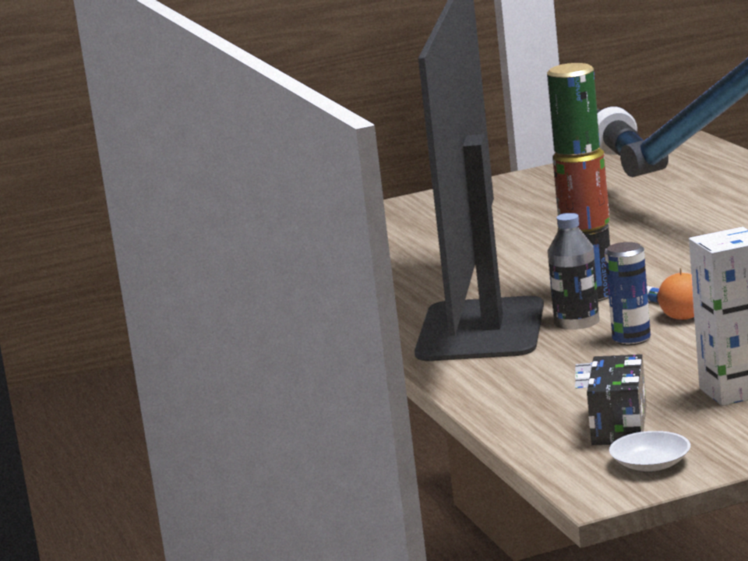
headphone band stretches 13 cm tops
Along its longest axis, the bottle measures 16 cm.
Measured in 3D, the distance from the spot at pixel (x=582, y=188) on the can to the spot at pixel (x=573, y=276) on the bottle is 14 cm.
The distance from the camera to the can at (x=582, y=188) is 293 cm.
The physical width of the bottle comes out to 6 cm.
